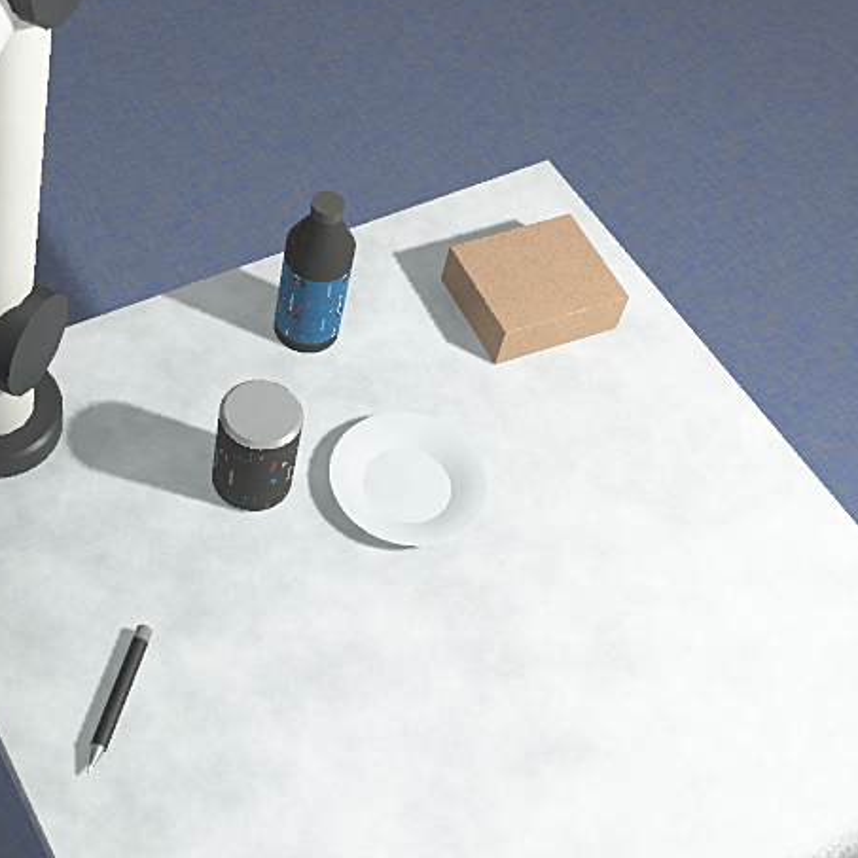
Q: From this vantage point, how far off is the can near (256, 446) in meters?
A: It's roughly 1.36 m from the lens.
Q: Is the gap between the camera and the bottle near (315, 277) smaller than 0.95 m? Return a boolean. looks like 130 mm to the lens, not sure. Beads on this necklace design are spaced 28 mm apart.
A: False
